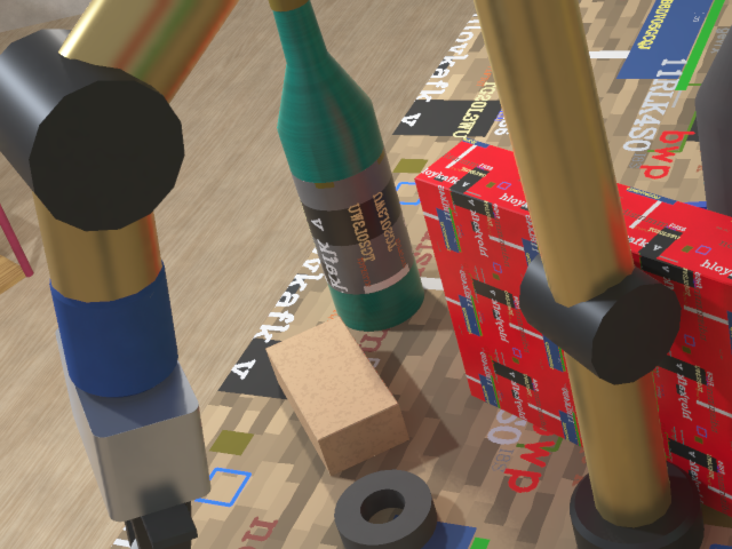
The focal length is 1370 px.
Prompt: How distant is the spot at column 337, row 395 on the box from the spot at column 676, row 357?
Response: 28.4 cm

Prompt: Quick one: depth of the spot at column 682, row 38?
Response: 138.2 cm

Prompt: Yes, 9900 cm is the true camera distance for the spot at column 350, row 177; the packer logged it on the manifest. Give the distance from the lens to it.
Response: About 103.8 cm, going by the photo. Is 9900 cm a typo?

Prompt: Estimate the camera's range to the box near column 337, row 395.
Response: 101.5 cm

